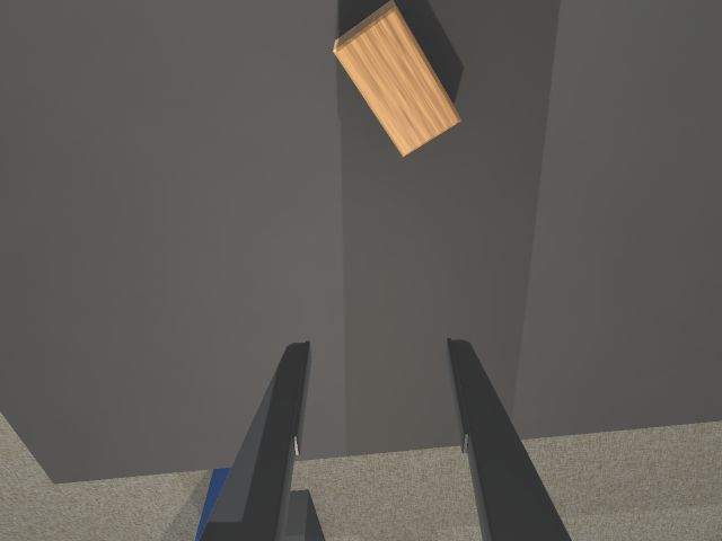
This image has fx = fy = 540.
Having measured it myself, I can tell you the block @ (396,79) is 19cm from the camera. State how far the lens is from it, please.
19cm from the camera.

